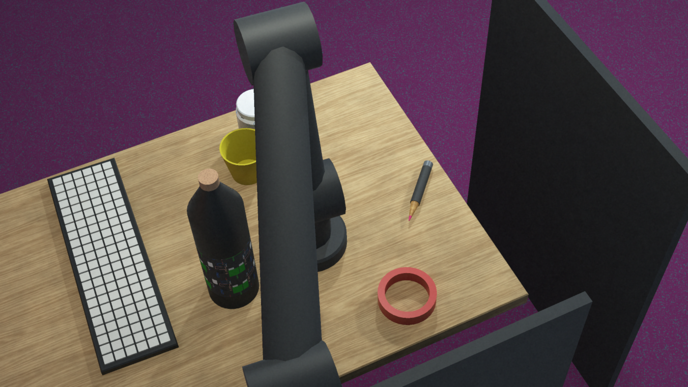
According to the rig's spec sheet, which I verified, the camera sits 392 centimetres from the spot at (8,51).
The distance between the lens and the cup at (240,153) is 234 centimetres.
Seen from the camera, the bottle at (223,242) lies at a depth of 190 centimetres.
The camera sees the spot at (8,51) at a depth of 392 centimetres.
